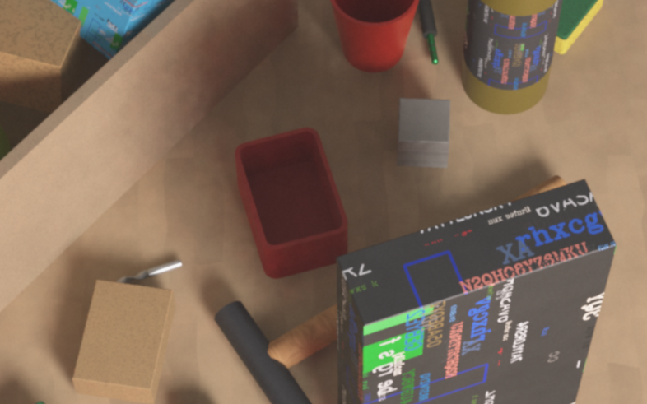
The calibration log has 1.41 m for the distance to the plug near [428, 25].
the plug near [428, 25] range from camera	1.41 m
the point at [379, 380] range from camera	1.1 m
